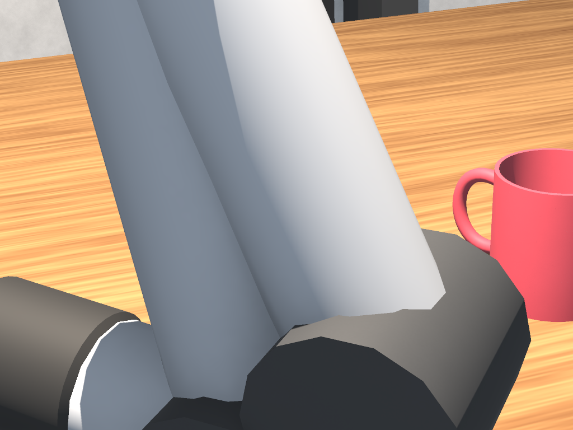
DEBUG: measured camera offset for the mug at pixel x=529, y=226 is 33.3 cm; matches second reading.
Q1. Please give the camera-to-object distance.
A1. 33.3 cm

